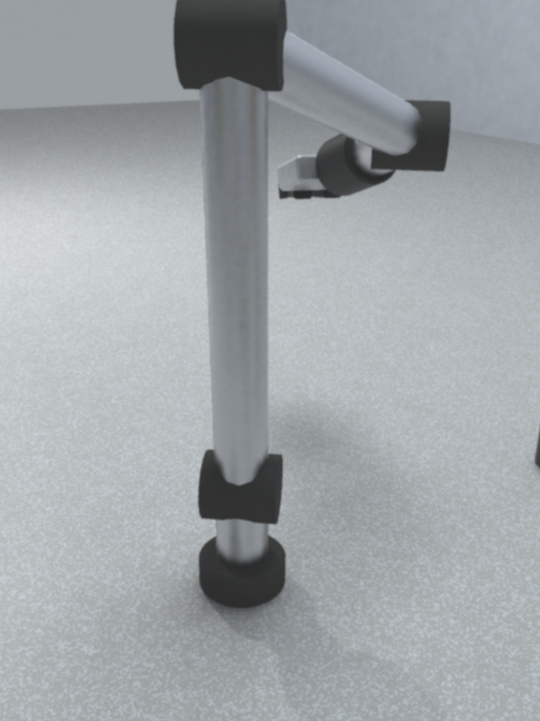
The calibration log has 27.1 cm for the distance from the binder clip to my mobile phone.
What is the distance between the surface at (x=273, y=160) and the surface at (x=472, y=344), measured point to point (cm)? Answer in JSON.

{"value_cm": 185.2}

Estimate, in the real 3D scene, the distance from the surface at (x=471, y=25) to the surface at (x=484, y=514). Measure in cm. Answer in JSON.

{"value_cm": 334.7}

